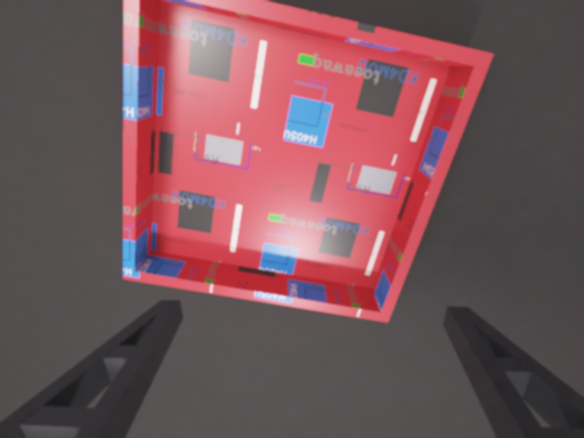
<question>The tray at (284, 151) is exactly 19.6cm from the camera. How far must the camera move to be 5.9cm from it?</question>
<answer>13.7cm</answer>
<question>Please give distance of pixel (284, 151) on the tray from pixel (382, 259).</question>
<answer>~9.6cm</answer>
